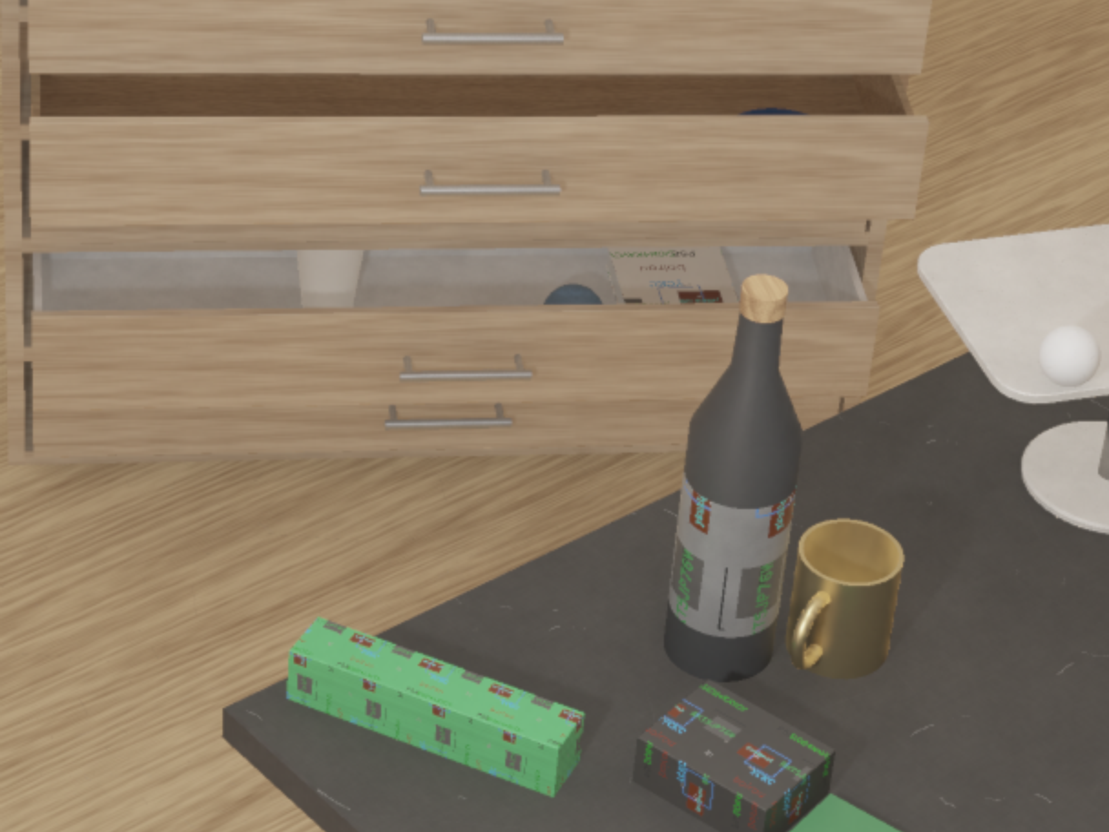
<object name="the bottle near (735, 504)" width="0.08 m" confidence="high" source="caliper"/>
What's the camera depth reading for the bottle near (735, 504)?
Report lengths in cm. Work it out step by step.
Real span ≈ 8.0 cm (as stated)
Edges: (685, 471), (795, 485)
Span in the image = √((795 − 685)² + (485 − 471)²) = 111 px
Focal length ≈ 3560 px
Depth = focal length × real span ÷ span in the image = 3560 × 8.0 ÷ 111 = 256.6 cm
